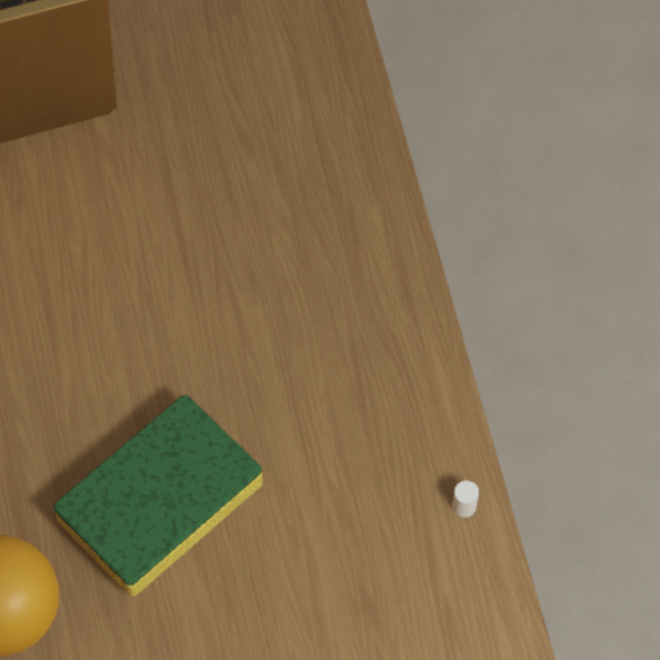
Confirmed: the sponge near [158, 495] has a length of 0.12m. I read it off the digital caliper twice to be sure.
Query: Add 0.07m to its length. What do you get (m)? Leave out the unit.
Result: 0.19
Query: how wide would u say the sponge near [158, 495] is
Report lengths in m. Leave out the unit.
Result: 0.08
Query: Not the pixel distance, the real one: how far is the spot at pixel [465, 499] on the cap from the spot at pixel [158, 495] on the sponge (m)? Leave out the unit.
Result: 0.2
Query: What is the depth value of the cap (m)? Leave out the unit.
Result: 1.39
